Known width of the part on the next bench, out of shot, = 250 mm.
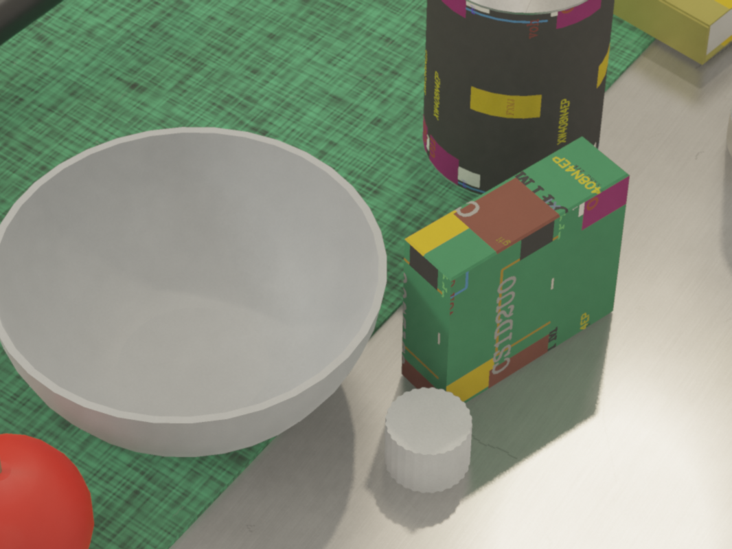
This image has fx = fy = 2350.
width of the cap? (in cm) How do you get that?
Distance from the camera ≈ 86.4 cm
Endpoints: (385, 439), (470, 441)
Apparent span = sqrt((470 - 385)^2 + (441 - 439)^2) = 85 px
Actual span = distance from the camera * apparent span / focal length = 86.4 * 85 / 2350 = 3.1 cm
